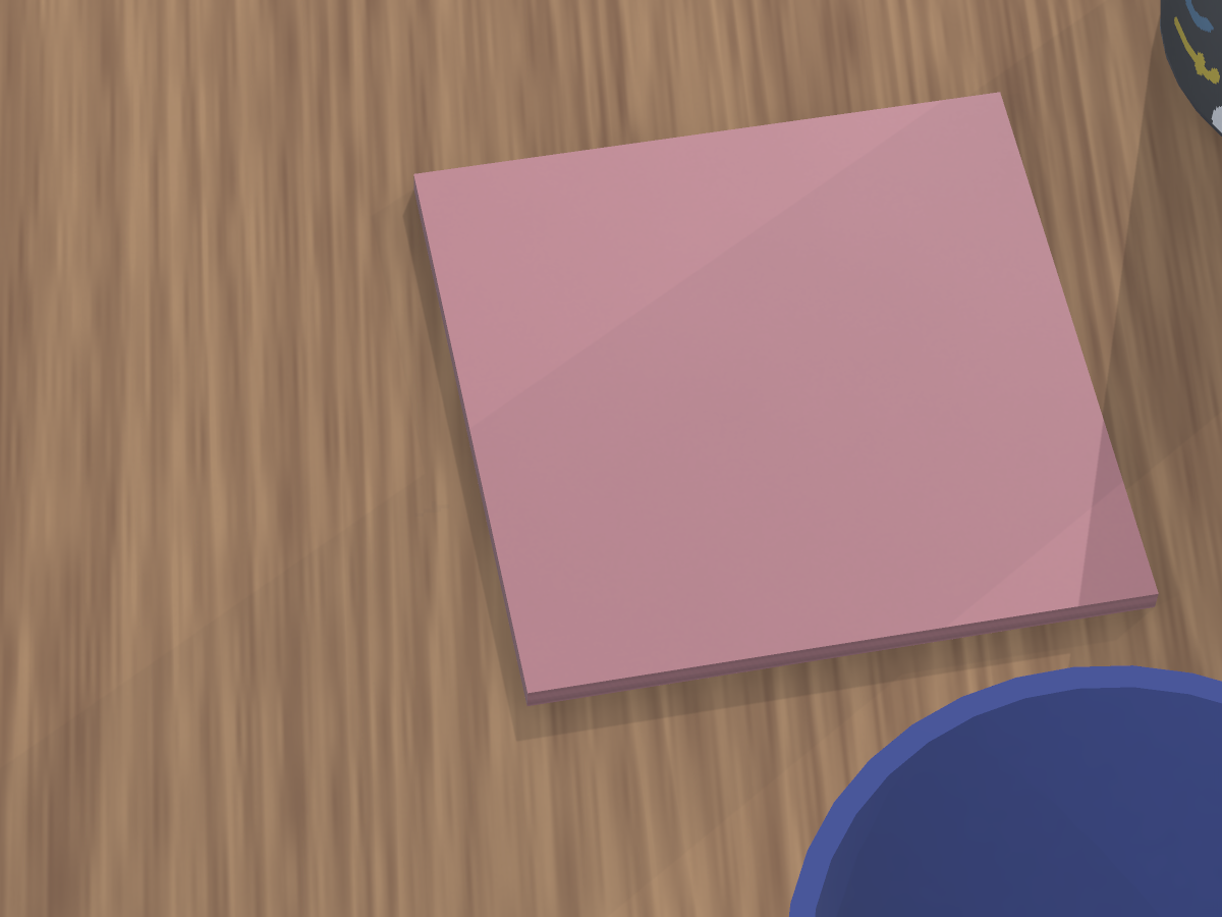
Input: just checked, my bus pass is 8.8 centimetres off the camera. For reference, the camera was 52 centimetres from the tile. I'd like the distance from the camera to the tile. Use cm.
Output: 52 centimetres
